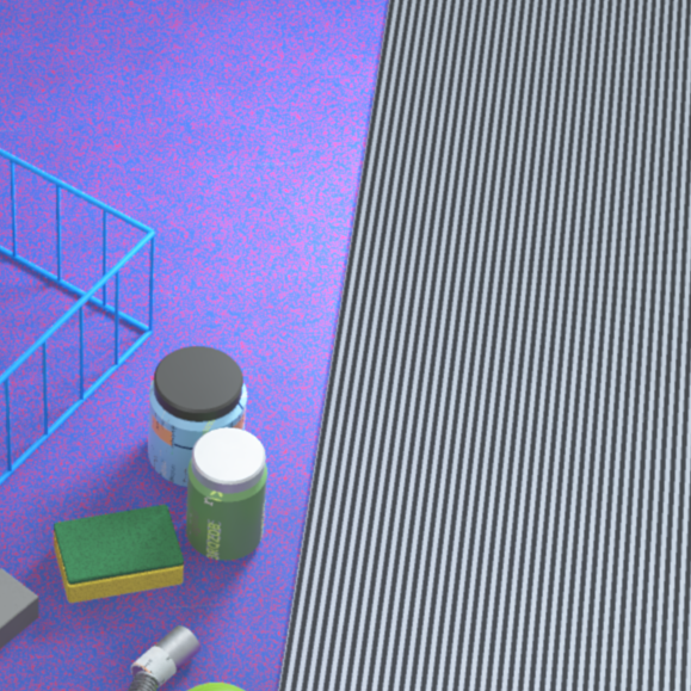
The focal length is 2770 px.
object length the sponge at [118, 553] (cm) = 9
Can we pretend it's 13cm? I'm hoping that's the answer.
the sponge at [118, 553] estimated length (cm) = 9
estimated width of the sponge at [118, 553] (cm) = 6
